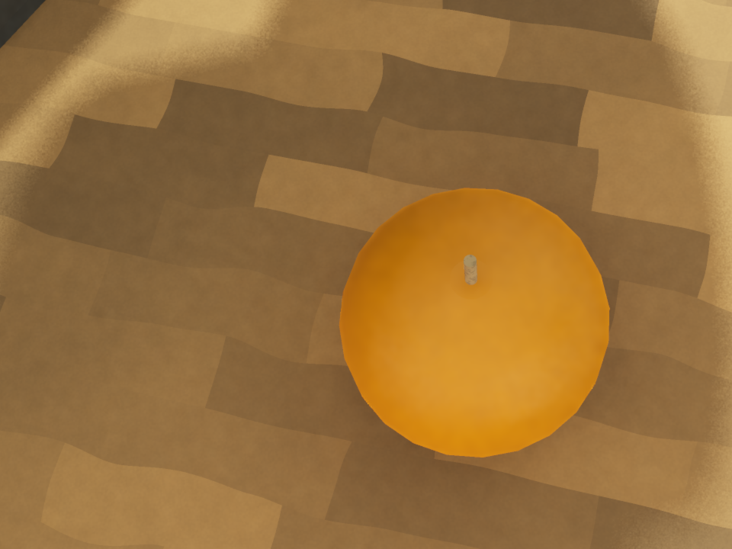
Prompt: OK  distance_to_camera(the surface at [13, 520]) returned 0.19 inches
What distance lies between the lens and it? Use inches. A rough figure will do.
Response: That 0.19 inches doesn't fit this picture. I'd estimate 10 inches.

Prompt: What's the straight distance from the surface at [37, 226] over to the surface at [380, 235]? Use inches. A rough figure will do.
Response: Roughly 4 inches in a straight line.

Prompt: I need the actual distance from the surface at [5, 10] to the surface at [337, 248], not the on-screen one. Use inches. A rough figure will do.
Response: Around 5 inches.

